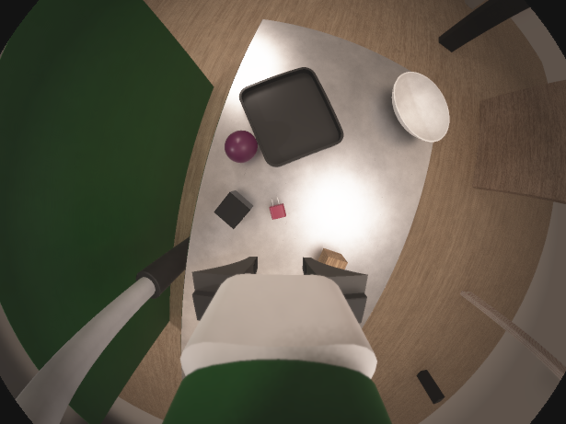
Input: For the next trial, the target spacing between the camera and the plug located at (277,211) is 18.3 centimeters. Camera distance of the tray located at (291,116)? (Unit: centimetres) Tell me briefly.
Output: 40.3 centimeters, roughly.
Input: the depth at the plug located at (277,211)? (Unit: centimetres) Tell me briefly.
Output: I'd estimate 41.8 centimeters.
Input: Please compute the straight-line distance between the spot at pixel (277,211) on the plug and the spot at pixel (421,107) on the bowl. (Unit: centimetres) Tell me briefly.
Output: 46.3 centimeters or so.
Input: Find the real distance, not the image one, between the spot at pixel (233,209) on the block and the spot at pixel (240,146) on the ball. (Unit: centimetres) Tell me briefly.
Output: Straight line: 12.1 centimeters.
